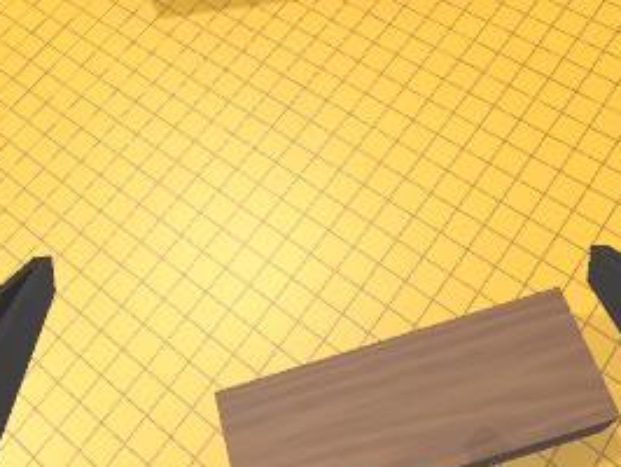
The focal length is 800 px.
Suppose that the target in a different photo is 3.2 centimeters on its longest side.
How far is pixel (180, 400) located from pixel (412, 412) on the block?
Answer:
It comes to 7.1 centimeters.
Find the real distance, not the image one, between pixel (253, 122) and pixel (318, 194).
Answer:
Somewhere around 3.7 centimeters.
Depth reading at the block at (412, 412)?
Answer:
21.4 centimeters, roughly.
